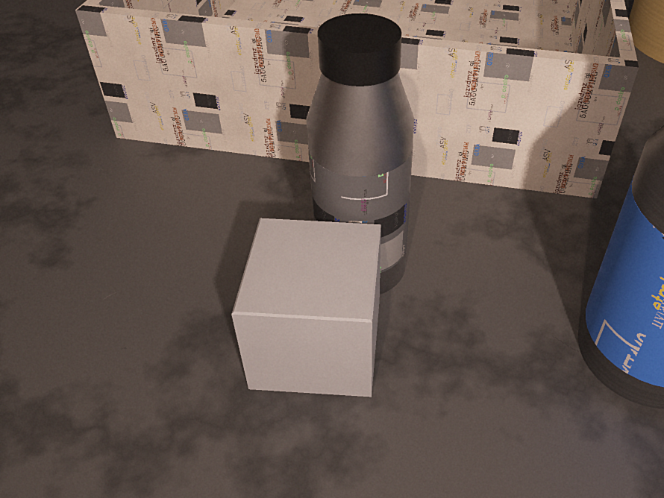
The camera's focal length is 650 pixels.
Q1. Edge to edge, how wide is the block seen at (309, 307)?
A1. 5.1 centimeters

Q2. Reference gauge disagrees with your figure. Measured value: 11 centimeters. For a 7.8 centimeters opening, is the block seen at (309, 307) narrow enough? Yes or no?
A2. no

